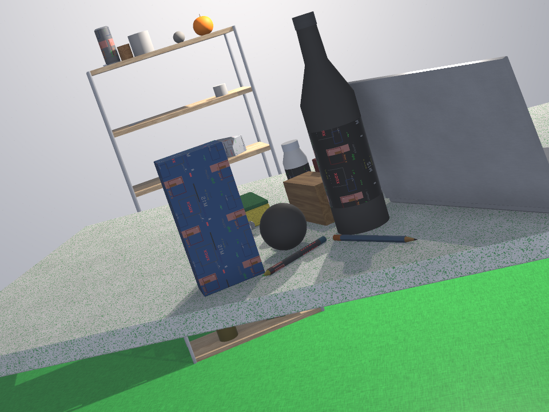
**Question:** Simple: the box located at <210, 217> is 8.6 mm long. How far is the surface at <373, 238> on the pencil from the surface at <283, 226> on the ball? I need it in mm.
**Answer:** 125 mm

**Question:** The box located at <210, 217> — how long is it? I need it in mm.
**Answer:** I think there's been a mix-up: it looks like 186 mm, not 8.6 mm.

